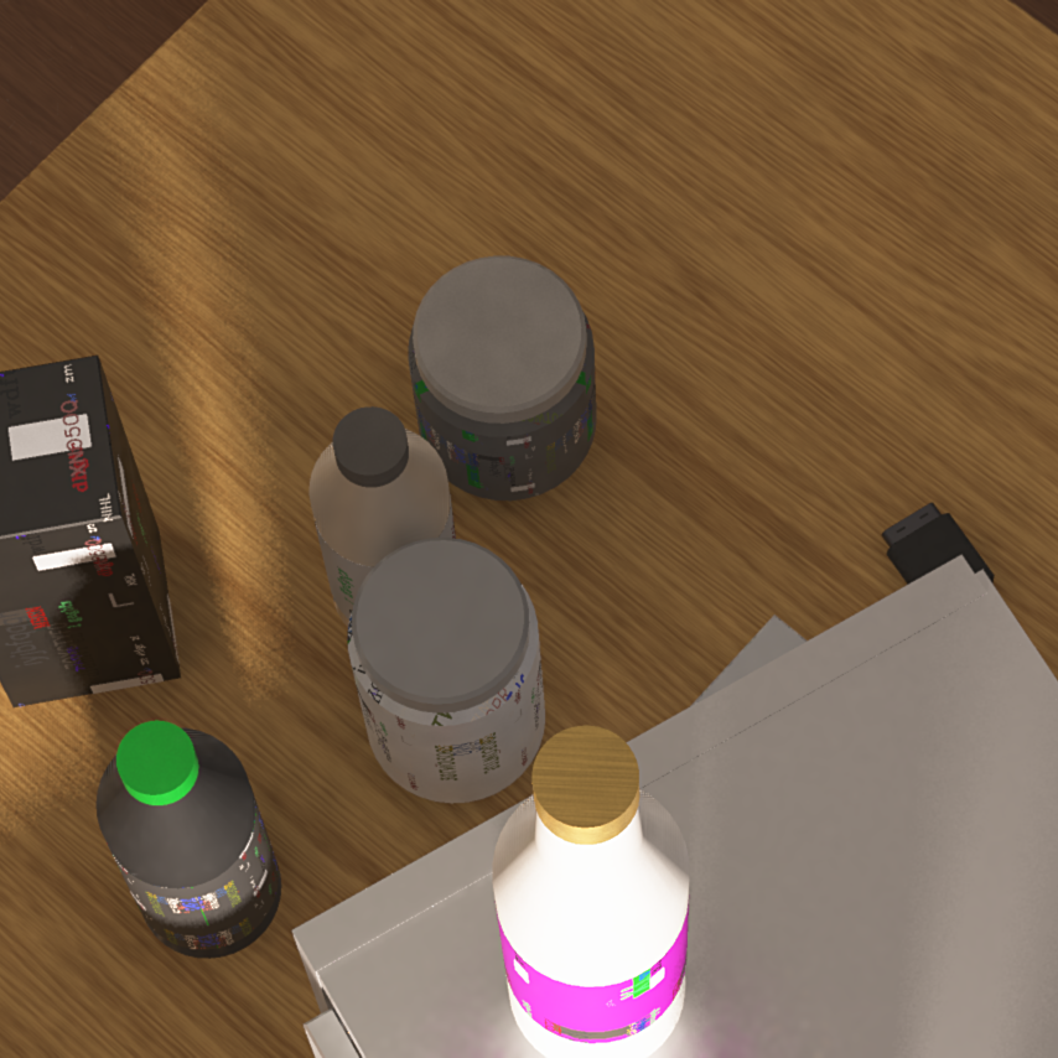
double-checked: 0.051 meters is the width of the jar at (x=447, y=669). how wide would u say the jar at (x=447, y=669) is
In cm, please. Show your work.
Actual size = 5.1 cm (your figure)
No estimate is needed, so the answer is 5.1 cm.
